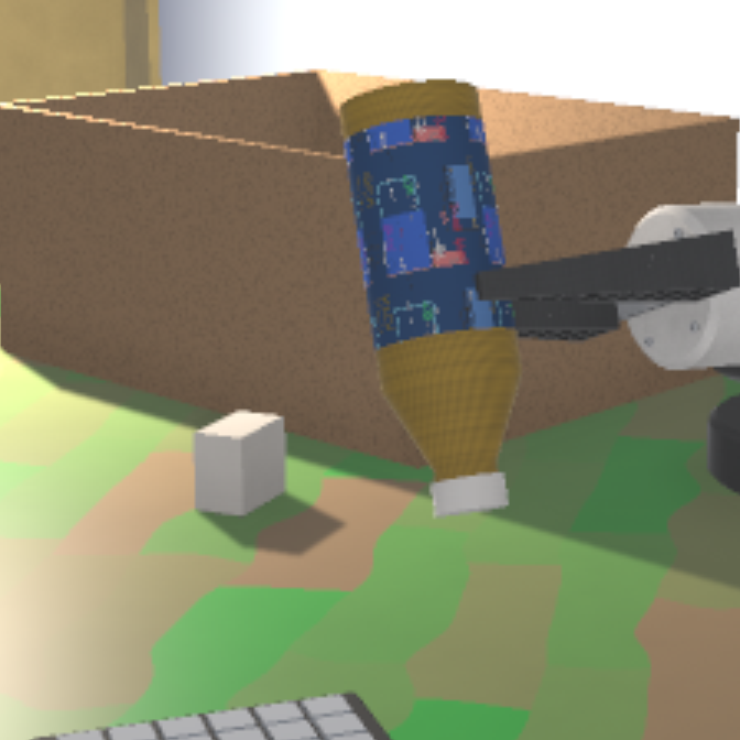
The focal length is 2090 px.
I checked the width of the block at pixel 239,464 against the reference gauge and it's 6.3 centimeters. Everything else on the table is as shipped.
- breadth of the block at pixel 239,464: 6.3 centimeters
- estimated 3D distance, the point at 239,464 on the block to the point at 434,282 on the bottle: 39.7 centimeters
